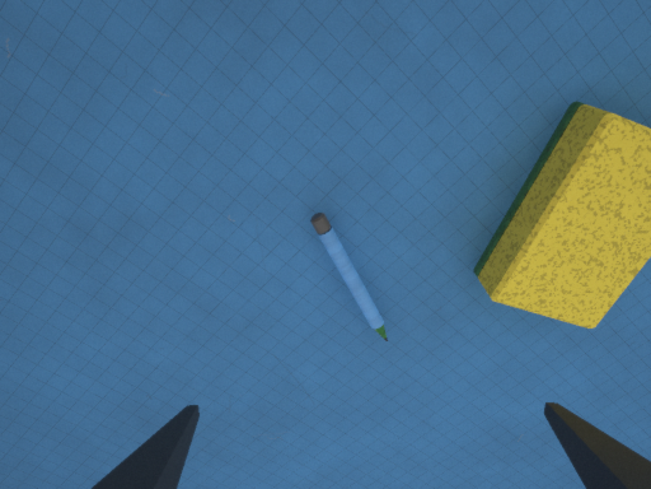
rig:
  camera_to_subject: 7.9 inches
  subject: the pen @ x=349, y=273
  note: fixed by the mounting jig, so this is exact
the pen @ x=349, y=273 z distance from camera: 7.9 inches
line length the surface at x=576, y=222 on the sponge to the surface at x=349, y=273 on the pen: 3.7 inches
